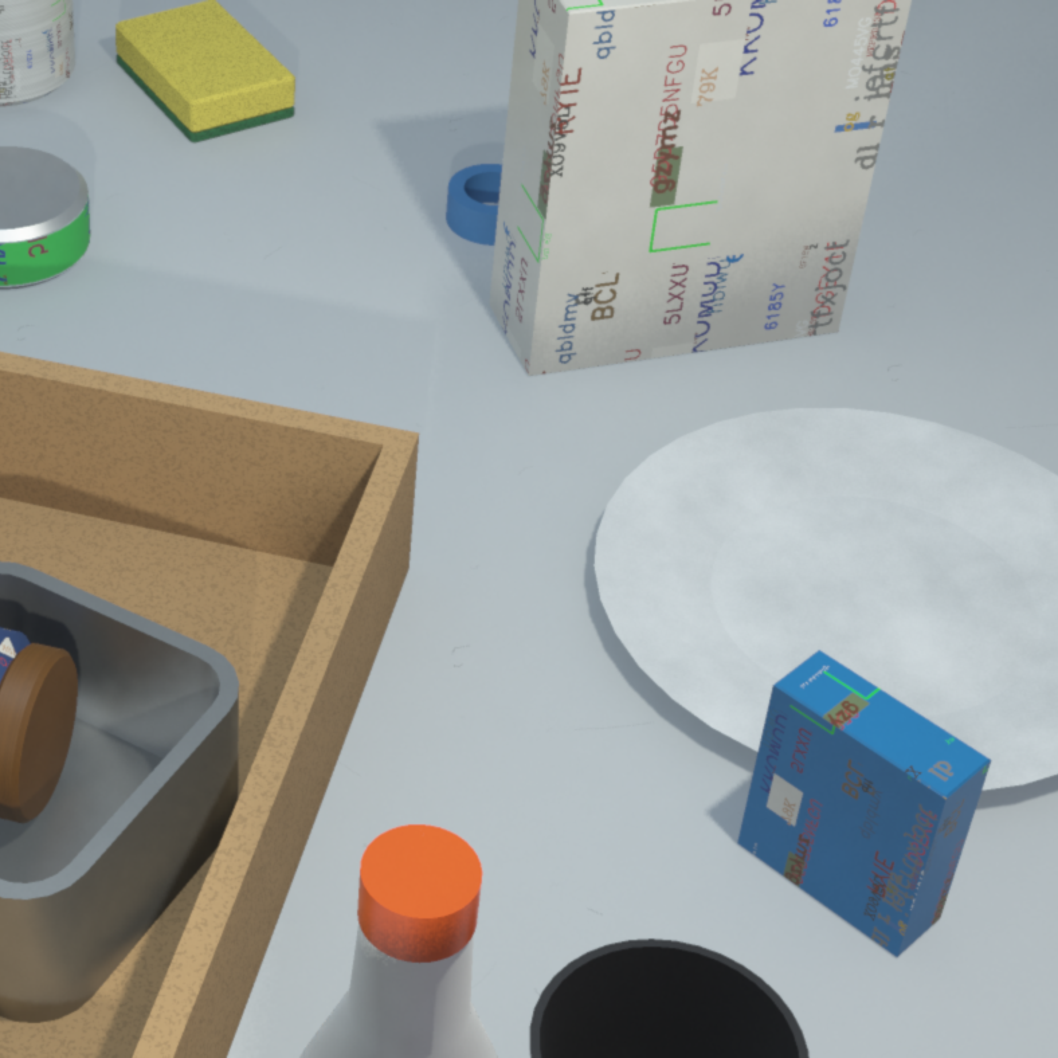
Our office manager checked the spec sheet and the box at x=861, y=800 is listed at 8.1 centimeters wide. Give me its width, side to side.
8.1 centimeters.

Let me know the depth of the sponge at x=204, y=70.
Approximately 125.4 centimeters.

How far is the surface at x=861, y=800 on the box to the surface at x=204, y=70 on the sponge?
Approximately 61.4 centimeters.

